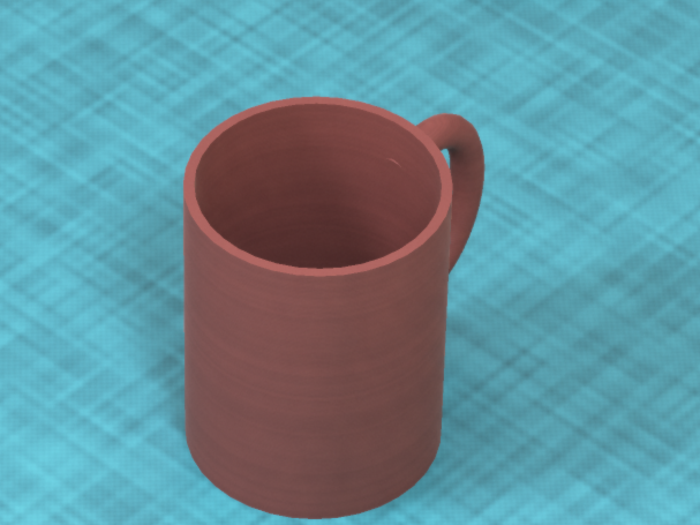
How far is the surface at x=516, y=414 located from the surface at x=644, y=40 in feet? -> 0.6
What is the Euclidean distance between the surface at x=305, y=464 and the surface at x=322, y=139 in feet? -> 0.3
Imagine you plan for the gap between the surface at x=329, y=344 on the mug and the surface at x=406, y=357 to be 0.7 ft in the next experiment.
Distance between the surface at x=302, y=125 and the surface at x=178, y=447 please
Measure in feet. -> 0.3
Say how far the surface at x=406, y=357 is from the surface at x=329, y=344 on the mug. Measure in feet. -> 0.1
